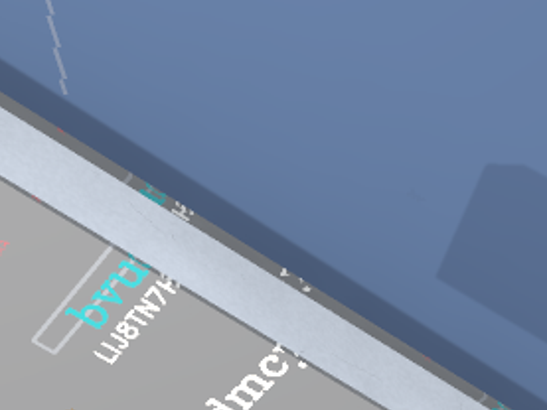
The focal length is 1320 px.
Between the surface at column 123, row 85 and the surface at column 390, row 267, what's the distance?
They're about 1.9 inches apart.
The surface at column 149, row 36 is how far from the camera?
Estimated at 6.9 inches.
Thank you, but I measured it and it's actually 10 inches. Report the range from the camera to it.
Based on your figure, 10 inches.
